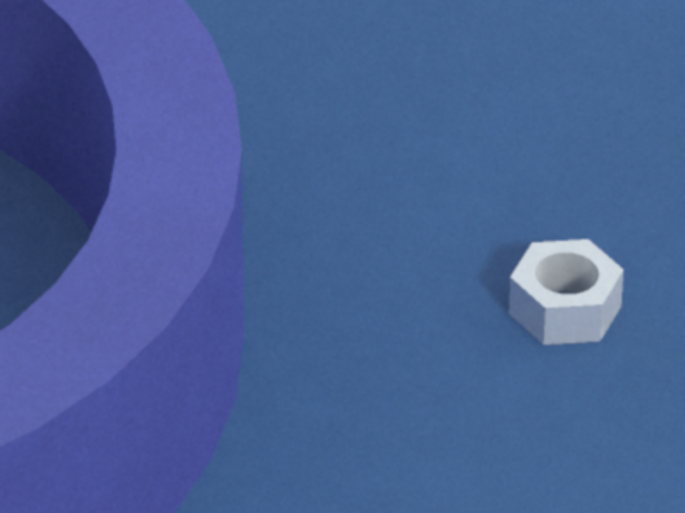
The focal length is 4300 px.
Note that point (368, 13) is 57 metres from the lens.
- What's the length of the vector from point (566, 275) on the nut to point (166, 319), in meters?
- 0.054 metres
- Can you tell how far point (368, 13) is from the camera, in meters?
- It looks closer to 0.458 metres, so I'd double-check that 57 metres.
